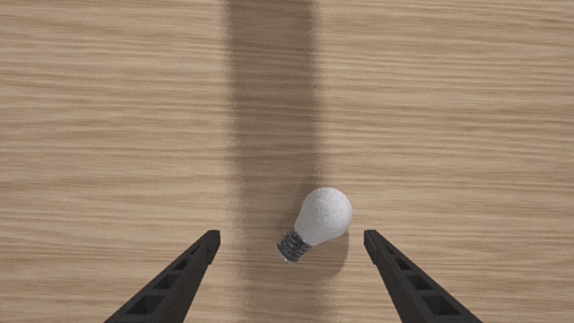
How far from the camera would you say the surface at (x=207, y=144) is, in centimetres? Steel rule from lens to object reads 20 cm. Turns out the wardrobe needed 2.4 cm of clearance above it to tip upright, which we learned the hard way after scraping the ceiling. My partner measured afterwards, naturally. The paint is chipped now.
In camera coordinates, the surface at (x=207, y=144) has a depth of 20 cm.
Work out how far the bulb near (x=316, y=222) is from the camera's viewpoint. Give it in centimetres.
The depth of the bulb near (x=316, y=222) is 17.9 cm.
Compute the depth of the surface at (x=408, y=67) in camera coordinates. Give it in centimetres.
The camera sees the surface at (x=408, y=67) at a depth of 19.4 cm.
